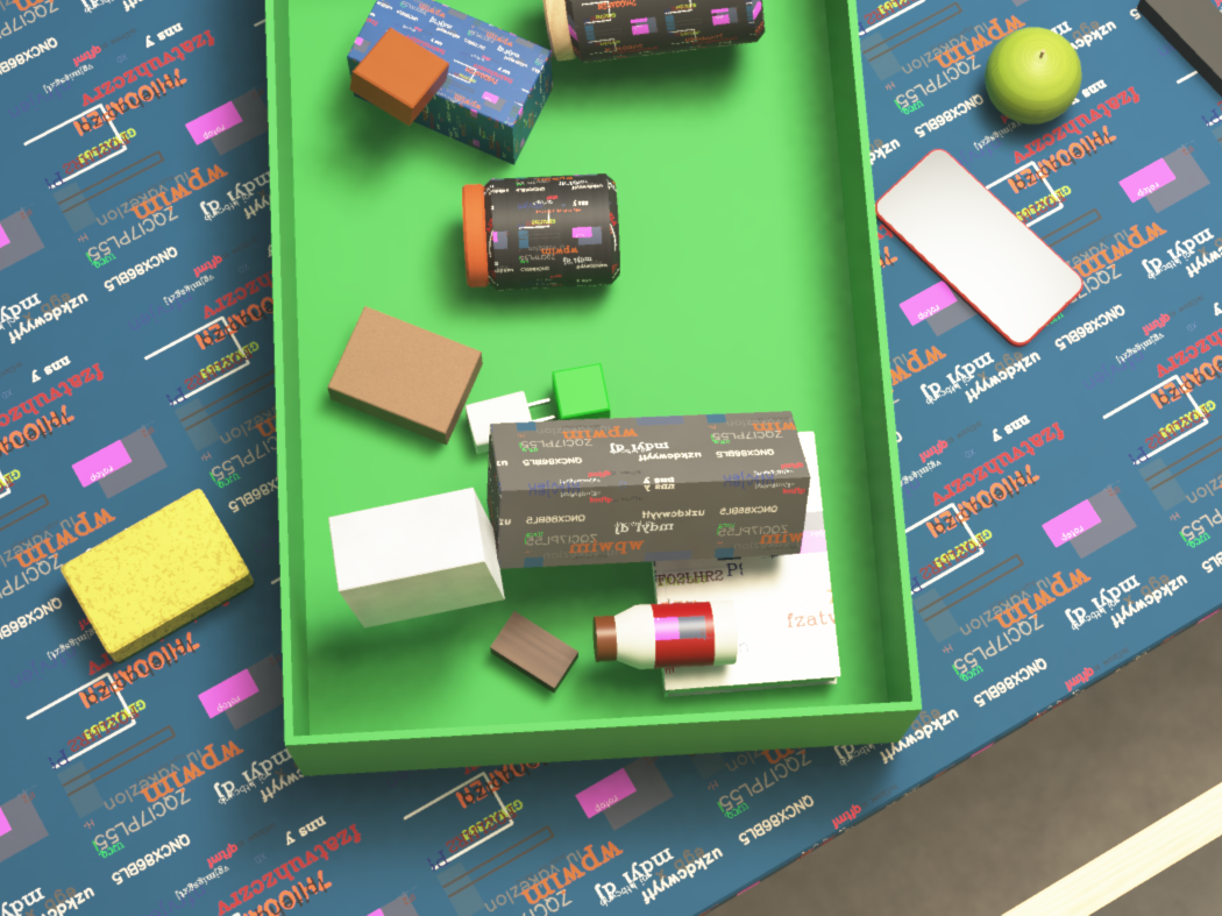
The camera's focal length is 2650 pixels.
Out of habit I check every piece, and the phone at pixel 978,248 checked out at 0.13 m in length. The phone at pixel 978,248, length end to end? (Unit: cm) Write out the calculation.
True span ≈ 13.0 cm (as stated)
So the length is 13.0 cm.
